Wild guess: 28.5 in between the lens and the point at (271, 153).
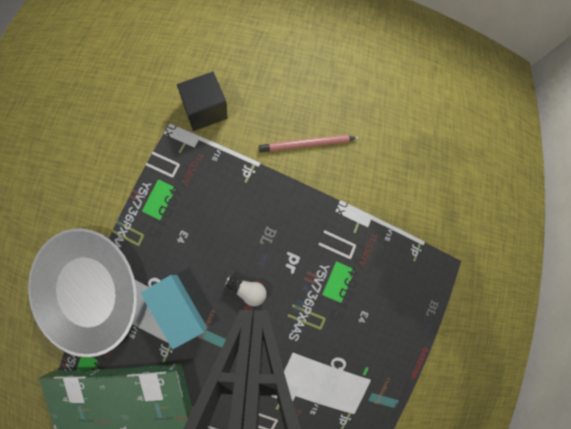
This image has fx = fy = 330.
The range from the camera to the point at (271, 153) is 16.4 in.
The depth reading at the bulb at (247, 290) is 14.1 in.
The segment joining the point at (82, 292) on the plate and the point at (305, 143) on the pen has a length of 13.5 in.
